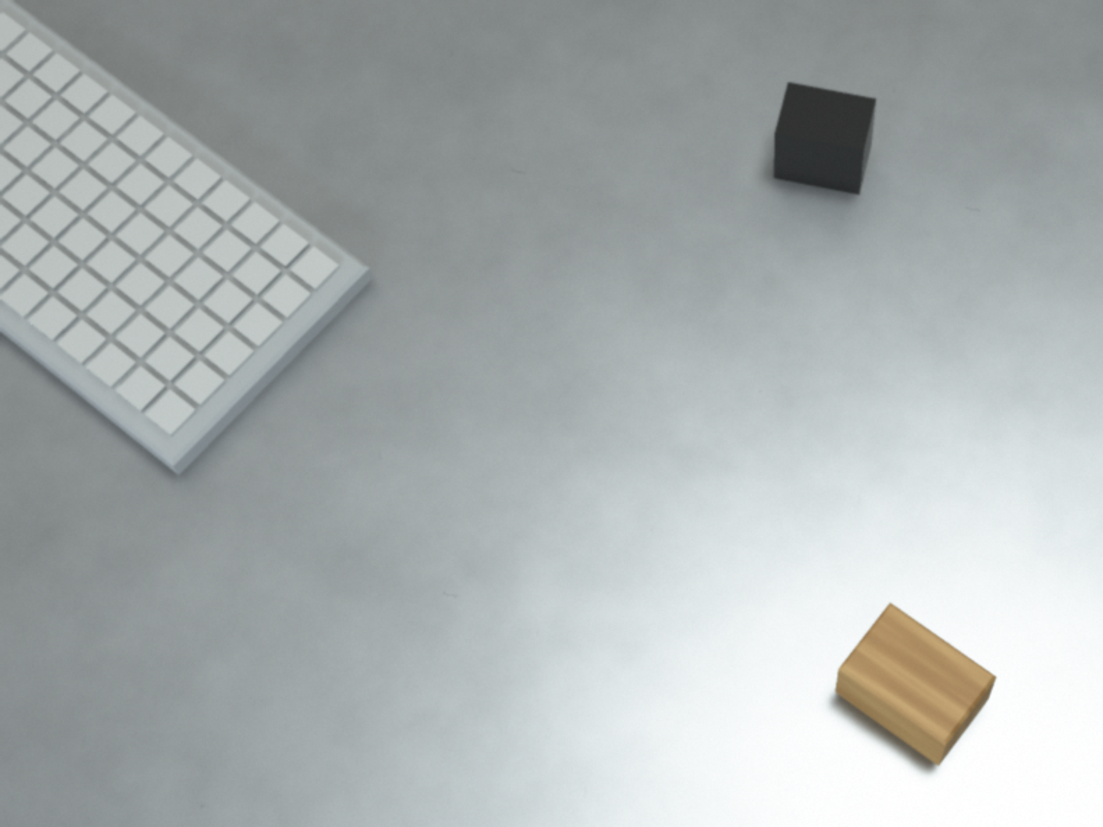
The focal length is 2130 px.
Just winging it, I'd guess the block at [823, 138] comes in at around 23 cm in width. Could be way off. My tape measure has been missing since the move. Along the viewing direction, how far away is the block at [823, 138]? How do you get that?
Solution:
Real span ≈ 4.4 cm
Edges: (776, 129), (871, 147)
Apparent span = √((871 − 776)² + (147 − 129)²) = 97 px
Depth = focal length × real span / apparent span = 2130 × 4.4 / 97 = 96.6 cm
